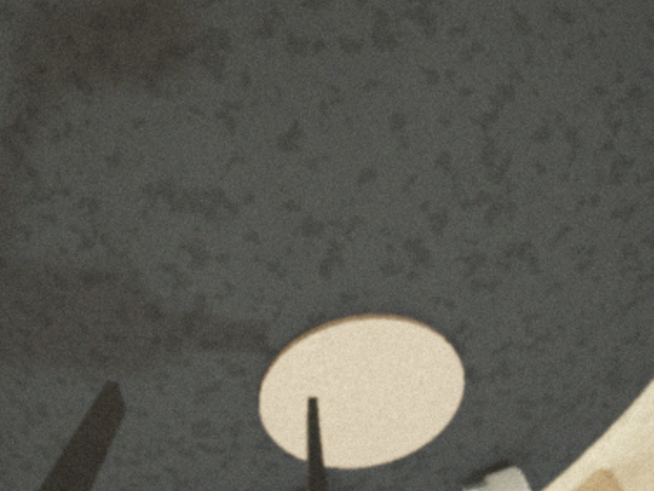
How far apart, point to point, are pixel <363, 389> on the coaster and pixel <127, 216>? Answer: 12.8 centimetres
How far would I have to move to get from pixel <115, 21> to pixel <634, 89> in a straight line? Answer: 21.3 centimetres
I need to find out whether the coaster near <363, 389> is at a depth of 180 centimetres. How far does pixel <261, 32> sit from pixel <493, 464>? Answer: 26.6 centimetres
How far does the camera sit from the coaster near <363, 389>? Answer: 18.8 centimetres
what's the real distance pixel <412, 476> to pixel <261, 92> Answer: 22.3 centimetres
